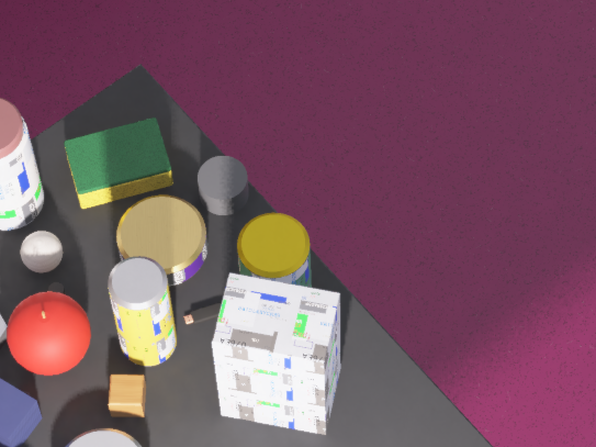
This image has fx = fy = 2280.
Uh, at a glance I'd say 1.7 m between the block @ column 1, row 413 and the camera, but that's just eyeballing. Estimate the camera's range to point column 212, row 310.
2.17 m
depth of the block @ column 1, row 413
2.09 m
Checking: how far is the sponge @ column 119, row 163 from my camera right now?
2.21 m
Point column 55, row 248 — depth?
2.17 m
